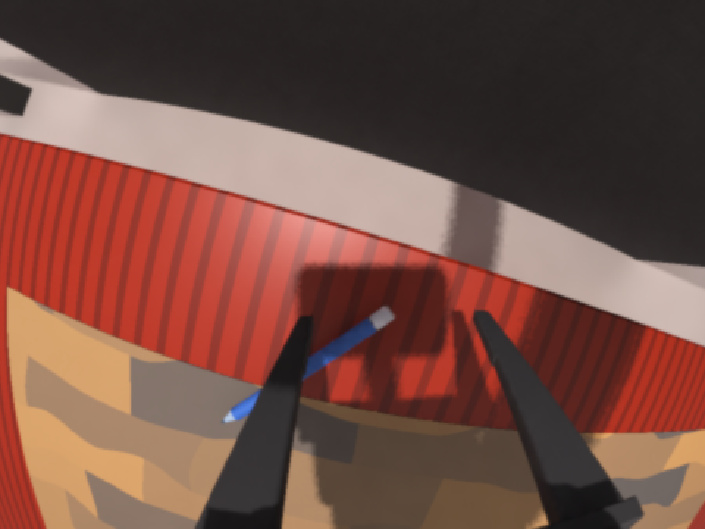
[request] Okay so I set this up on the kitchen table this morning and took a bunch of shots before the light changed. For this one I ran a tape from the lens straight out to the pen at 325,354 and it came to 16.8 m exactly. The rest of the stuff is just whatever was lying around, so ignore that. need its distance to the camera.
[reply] I think there's been a mix-up: it looks like 16.8 centimetres, not 16.8 m.
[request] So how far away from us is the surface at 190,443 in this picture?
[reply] Roughly 18 centimetres
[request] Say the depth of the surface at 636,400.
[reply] Roughly 18.4 centimetres
